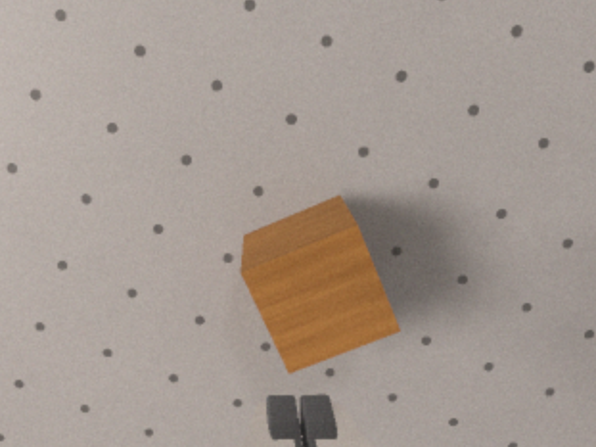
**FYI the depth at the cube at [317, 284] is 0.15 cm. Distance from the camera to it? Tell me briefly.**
I think there's been a mix-up: it looks like 16.7 cm, not 0.15 cm.

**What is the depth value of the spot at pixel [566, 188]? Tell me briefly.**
Approximately 20.3 cm.

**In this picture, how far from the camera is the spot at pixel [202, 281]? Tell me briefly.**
Somewhere near 20.4 cm.

